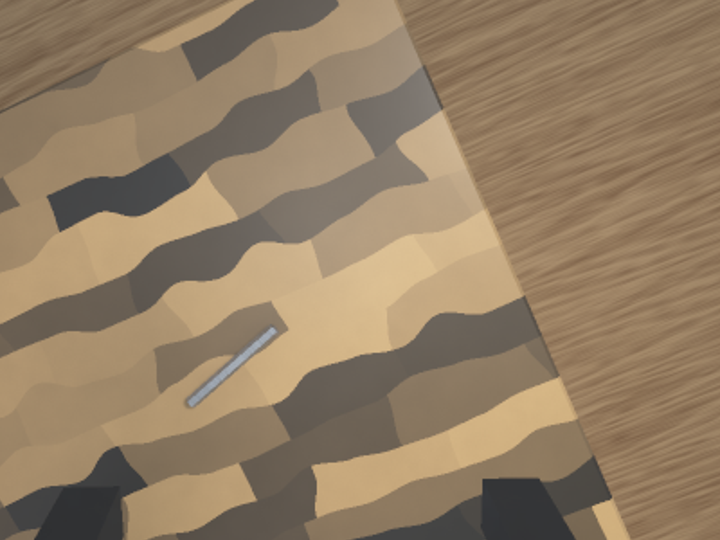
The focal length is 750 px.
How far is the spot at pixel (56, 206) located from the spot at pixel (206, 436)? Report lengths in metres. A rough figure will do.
0.16

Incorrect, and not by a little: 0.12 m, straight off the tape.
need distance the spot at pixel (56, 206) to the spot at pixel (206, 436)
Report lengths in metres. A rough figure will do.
0.12

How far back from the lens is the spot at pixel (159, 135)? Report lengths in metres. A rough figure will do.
0.31

